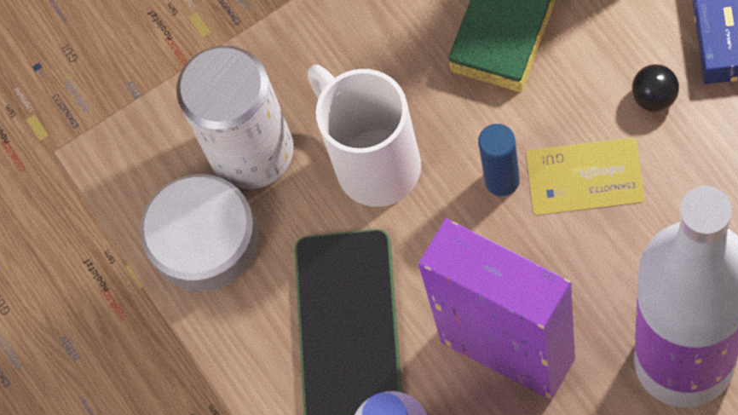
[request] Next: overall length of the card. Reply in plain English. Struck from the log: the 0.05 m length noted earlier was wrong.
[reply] About 0.09 m.
